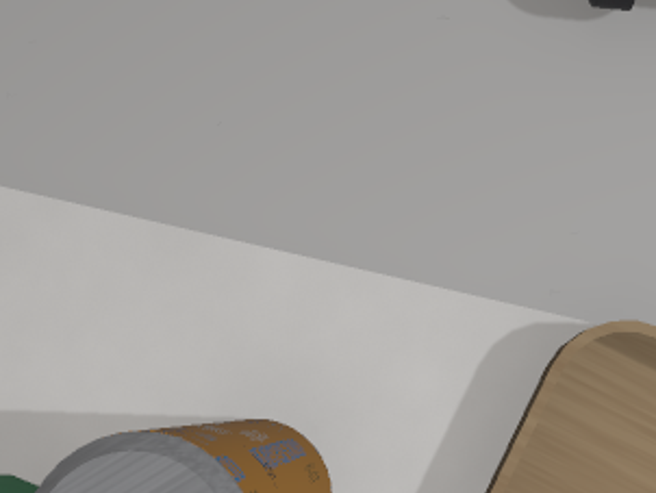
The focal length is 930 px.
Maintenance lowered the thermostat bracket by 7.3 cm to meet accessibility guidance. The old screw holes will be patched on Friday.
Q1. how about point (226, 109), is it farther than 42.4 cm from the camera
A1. No.

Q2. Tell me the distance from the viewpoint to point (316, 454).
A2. 31.3 cm.

